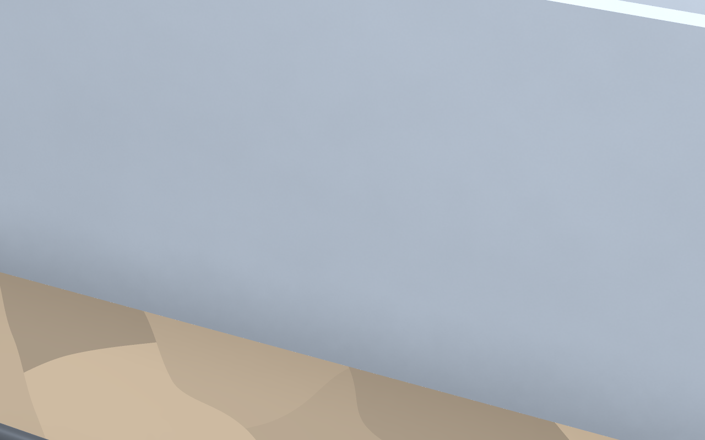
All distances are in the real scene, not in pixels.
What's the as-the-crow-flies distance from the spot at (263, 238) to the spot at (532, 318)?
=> 11.1cm
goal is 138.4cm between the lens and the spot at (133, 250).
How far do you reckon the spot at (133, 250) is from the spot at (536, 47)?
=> 20.4cm
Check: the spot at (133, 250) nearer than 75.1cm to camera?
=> Yes
